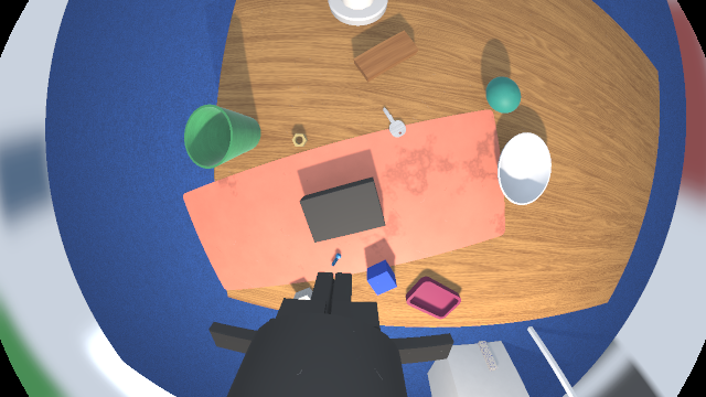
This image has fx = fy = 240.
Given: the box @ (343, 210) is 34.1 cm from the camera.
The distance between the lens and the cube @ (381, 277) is 36.4 cm.
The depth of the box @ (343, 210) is 34.1 cm.
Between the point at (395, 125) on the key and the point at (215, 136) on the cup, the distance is 27 cm.
